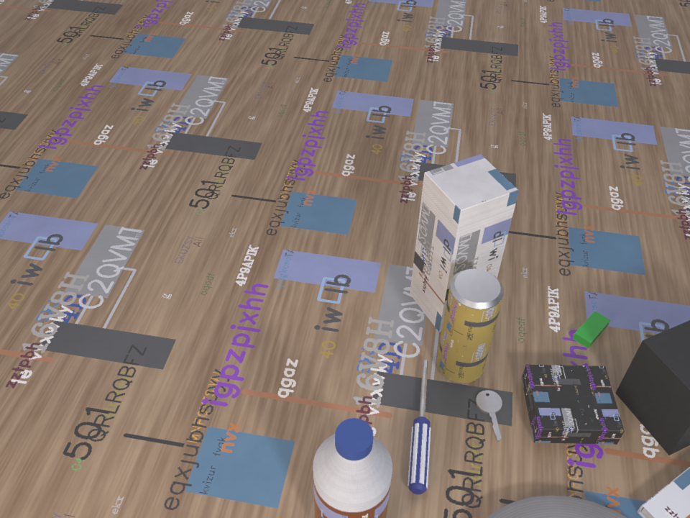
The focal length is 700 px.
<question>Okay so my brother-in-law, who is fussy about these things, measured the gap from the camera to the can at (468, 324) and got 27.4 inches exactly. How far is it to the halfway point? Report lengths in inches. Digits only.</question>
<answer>13.7</answer>
